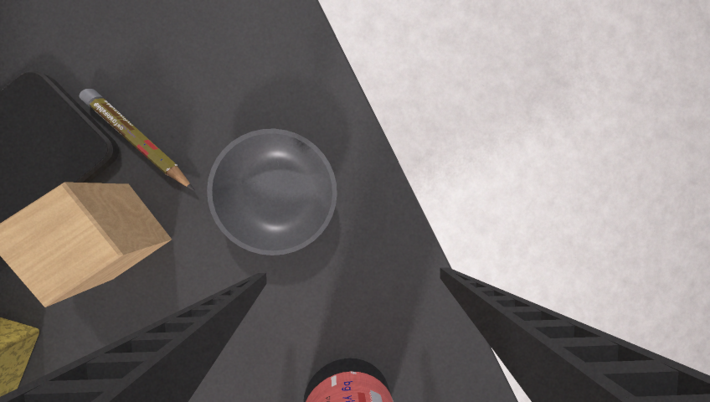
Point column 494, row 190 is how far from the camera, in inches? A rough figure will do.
Approximately 45 inches
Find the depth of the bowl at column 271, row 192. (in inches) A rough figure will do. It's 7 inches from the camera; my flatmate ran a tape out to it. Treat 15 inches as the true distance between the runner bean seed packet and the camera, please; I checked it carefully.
7 inches
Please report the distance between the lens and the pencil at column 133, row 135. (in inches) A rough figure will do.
Approximately 6 inches
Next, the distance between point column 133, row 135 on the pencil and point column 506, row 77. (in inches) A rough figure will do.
Approximately 51 inches
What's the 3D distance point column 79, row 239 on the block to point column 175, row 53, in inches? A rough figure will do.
Approximately 5 inches
